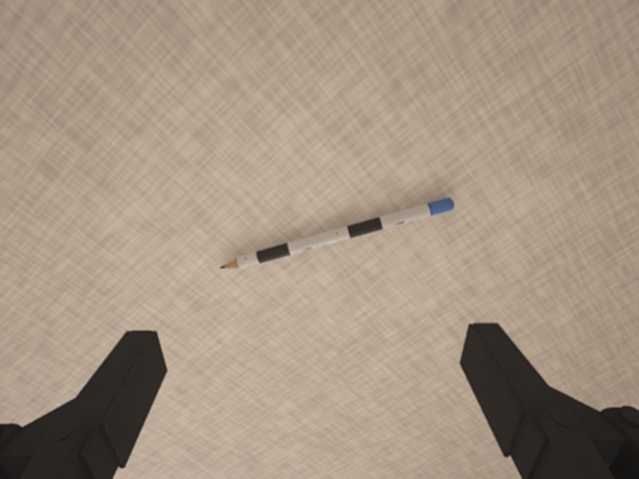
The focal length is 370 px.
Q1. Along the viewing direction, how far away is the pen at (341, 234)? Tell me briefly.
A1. Somewhere near 0.196m.

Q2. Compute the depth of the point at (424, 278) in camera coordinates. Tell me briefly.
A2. The depth is 0.22m.

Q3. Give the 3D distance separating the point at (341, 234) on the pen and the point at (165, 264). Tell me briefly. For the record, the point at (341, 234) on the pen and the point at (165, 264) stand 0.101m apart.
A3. Based on your figure, 0.101m.

